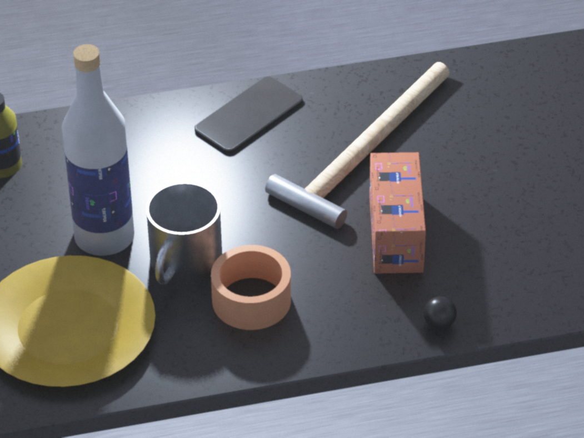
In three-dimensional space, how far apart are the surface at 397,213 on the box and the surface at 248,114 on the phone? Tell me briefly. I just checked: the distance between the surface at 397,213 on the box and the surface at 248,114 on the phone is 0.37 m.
0.37 m, as you mentioned.
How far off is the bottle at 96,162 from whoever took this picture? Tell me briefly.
2.91 m.
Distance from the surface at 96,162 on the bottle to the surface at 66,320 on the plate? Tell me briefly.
I get 0.23 m.
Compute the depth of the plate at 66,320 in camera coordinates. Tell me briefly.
2.95 m.
